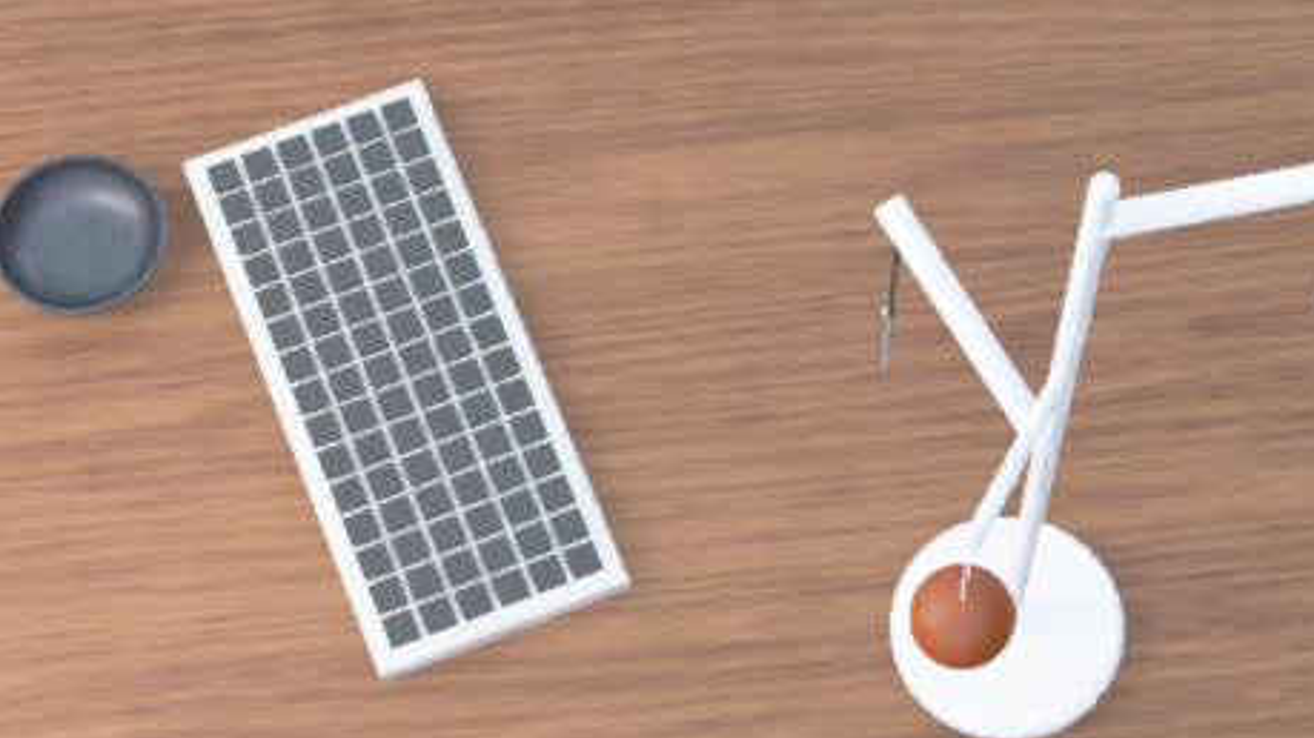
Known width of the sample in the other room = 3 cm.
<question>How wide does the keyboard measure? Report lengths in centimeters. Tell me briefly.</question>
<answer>The keyboard measures 12.7 cm across.</answer>
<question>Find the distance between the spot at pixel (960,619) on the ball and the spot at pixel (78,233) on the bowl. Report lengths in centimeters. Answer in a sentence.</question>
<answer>Measured point to point, the spot at pixel (960,619) on the ball and the spot at pixel (78,233) on the bowl are 60.7 cm apart.</answer>
